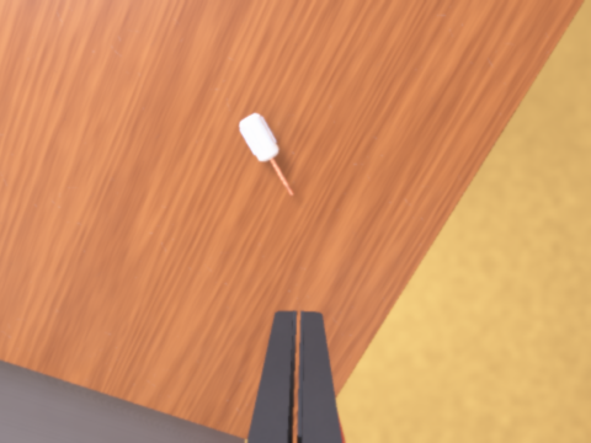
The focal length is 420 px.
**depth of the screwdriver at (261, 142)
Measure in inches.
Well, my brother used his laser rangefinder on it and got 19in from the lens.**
Depth: 19in.

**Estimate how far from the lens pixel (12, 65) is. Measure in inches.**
The depth is 18.2in.

